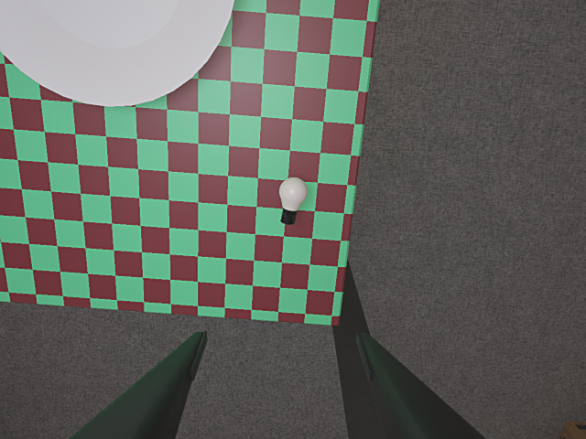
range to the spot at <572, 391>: 154 cm
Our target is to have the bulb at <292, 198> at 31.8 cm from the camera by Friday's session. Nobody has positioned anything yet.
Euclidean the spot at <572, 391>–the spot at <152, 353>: 162.2 cm
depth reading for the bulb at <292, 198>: 34.6 cm
